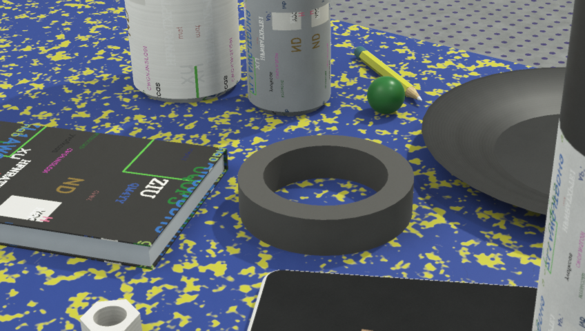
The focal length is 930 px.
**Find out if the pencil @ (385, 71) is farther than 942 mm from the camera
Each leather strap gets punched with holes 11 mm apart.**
no

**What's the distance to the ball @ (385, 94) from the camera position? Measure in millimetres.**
Roughly 676 mm from the viewpoint.

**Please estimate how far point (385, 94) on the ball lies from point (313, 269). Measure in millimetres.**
That's roughly 201 mm.

